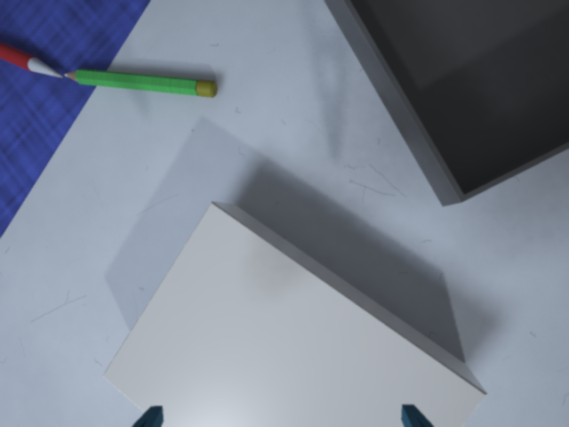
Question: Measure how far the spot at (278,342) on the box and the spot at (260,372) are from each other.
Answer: 0.015 m or so.

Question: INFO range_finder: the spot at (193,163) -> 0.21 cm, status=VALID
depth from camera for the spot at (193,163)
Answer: 0.21 cm can't be right. It looks like about 0.209 m.

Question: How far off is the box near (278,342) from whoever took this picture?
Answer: Looks like 0.164 m.

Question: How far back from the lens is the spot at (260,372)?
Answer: I'd estimate 0.165 m.

